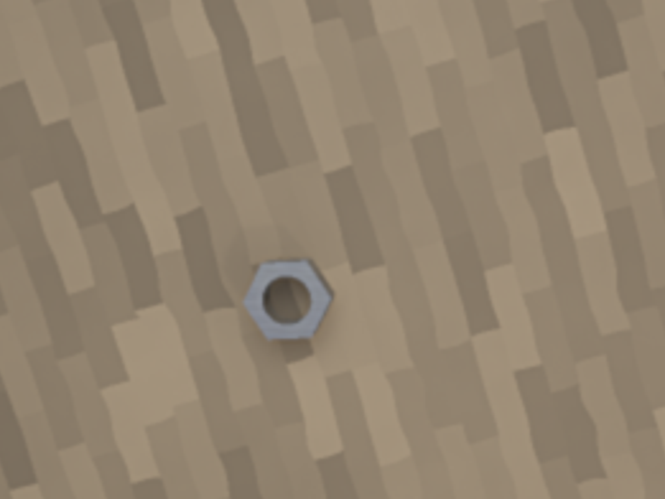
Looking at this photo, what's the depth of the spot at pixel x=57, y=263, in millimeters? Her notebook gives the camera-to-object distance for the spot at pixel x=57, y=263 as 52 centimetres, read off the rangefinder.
520 mm.
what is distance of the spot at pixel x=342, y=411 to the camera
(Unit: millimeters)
509 mm.
